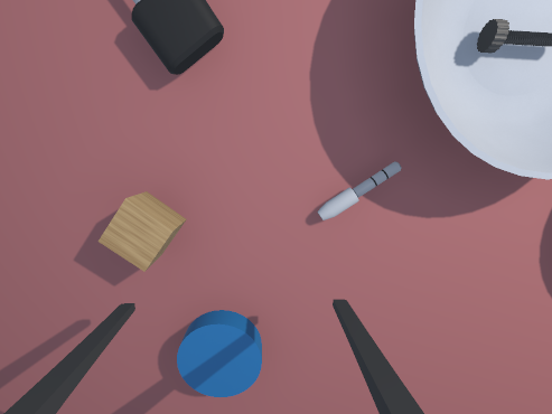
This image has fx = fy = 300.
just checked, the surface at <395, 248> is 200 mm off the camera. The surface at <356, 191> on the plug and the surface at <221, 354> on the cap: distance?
134 mm
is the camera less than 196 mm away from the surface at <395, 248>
No
